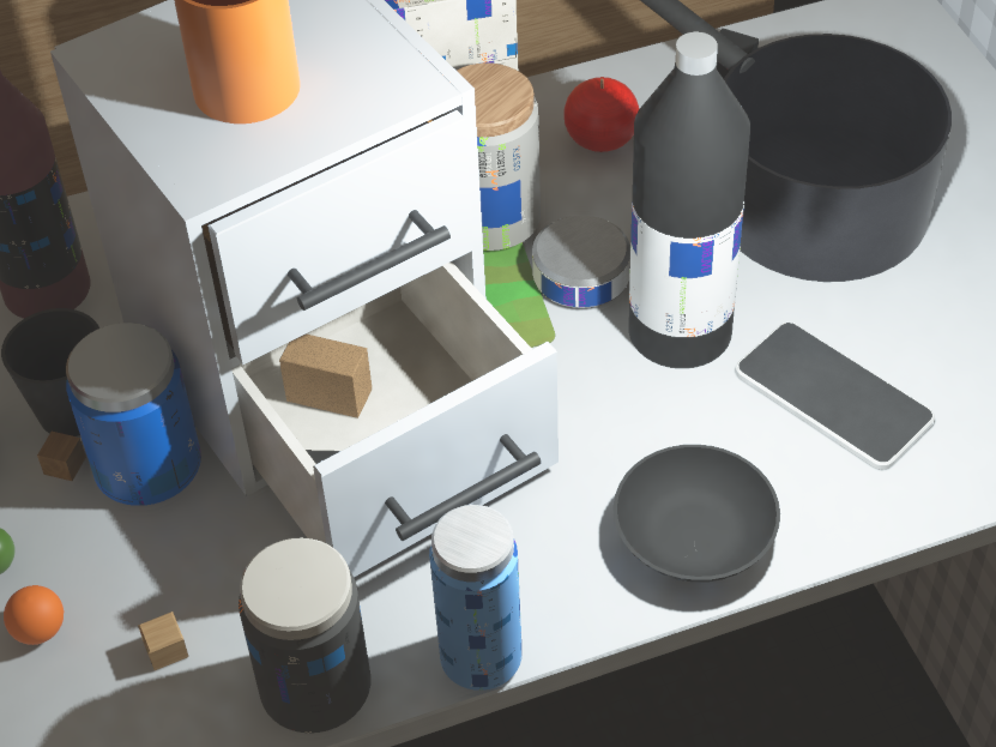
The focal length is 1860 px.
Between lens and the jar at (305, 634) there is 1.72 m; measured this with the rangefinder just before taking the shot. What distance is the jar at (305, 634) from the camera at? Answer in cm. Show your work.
Distance from the camera = 172.0 cm (as stated)
Answer: 172.0 cm
